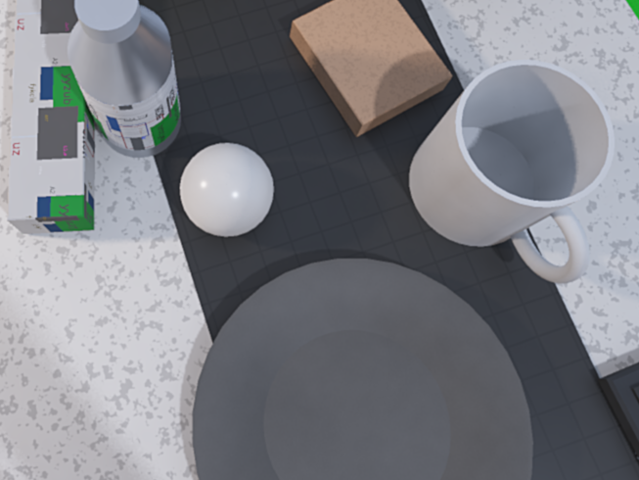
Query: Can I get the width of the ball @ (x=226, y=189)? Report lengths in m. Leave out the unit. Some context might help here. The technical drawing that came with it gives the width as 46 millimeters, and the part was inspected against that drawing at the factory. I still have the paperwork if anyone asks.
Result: 0.046
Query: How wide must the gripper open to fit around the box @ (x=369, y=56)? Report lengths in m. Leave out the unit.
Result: 0.062
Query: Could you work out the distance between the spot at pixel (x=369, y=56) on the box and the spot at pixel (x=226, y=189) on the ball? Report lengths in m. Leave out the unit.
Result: 0.119
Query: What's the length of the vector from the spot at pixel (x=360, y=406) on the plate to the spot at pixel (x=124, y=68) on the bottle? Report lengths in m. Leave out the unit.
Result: 0.2
